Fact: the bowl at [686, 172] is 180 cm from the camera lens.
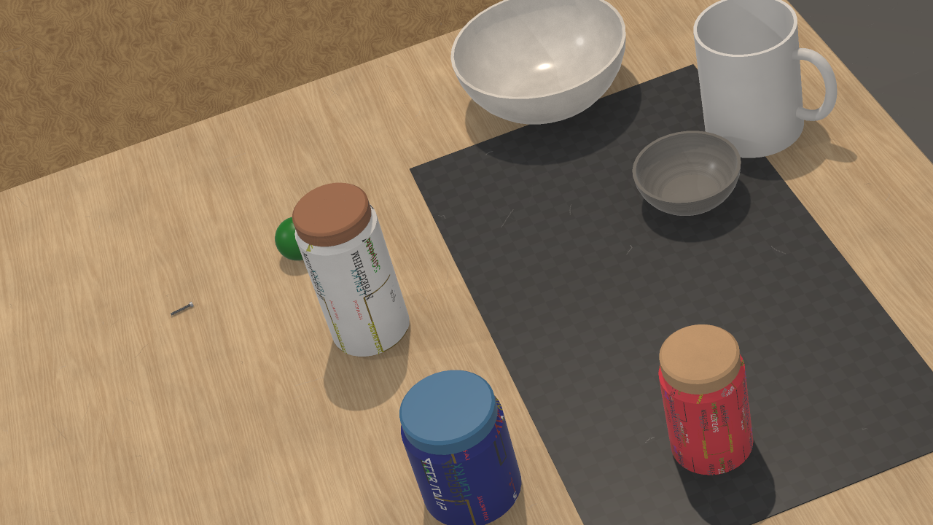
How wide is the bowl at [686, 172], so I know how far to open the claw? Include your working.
Distance from the camera ≈ 180.0 cm (from the question)
Endpoints: (633, 173), (739, 173)
Apparent size = 739 − 633 = 106 px
Focal length ≈ 1600 px
Physical size = distance from the camera × apparent size / focal length = 180.0 × 106 / 1600 = 11.9 cm
